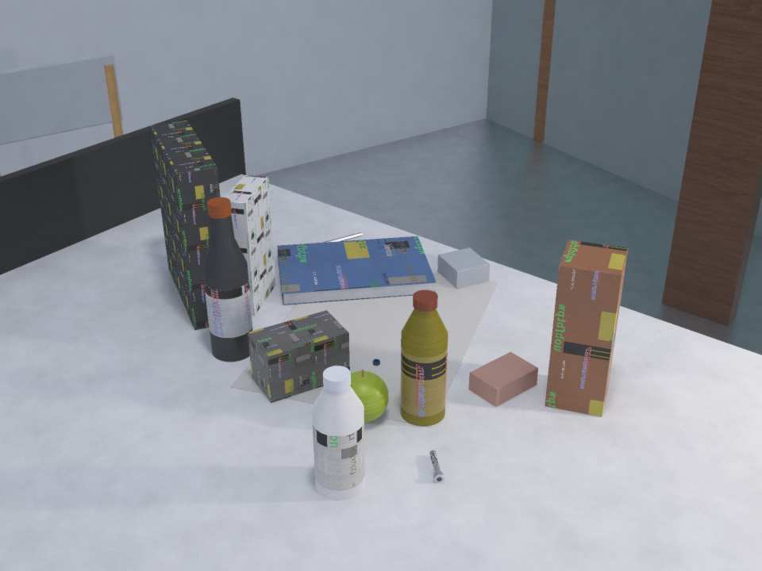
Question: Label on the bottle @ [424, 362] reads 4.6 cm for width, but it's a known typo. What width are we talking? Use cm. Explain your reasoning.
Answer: Distance ≈ 115.1 cm
Edge pixels: (400, 357), (446, 358)
Apparent size = √((446 - 400)² + (358 - 357)²) = 46 px
Focal length ≈ 940 px
Real size = distance · apparent size / focal length = 115.1 · 46 / 940 = 5.6 cm
